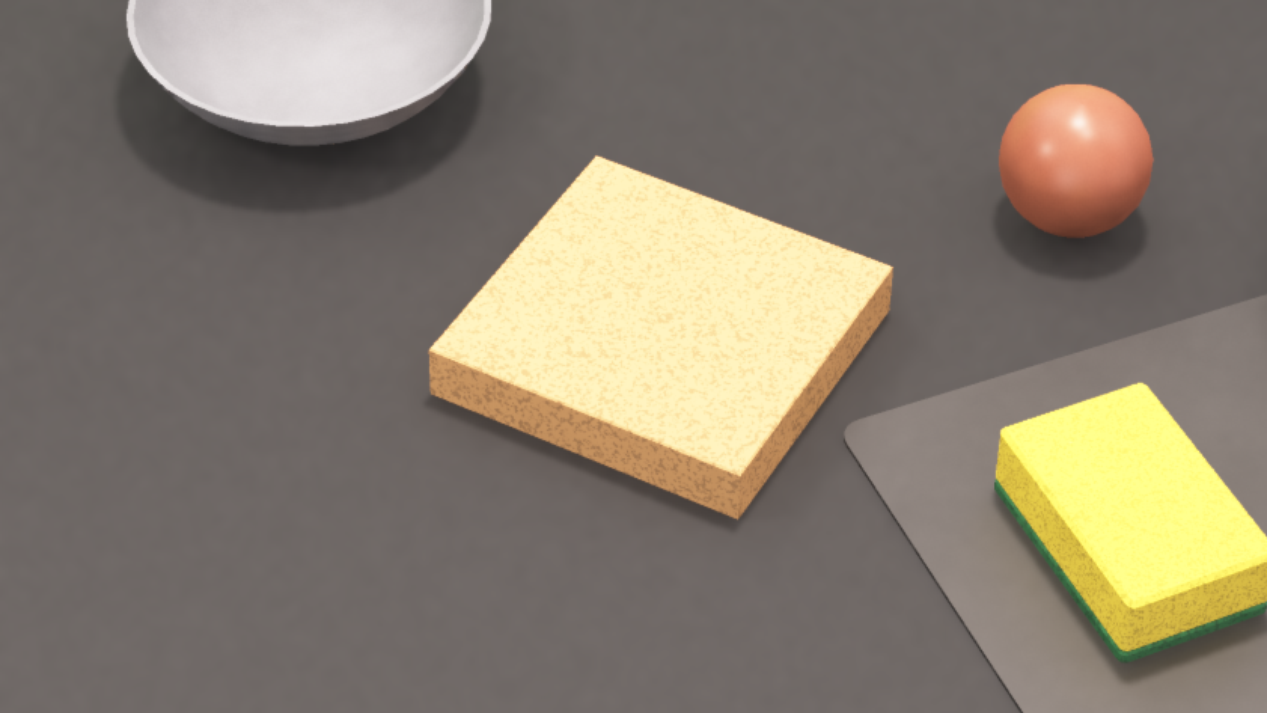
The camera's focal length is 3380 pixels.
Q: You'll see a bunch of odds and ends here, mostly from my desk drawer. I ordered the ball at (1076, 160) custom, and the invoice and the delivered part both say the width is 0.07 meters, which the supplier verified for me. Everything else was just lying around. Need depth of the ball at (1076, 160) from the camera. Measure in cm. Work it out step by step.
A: Physical size = 7.0 cm, as given
Opposite edges: (999, 161), (1151, 161)
Size in the image = 1151 − 999 = 152 px
Distance from the camera = focal length × physical size ÷ size in the image = 3380 × 7.0 ÷ 152 = 155.7 cm
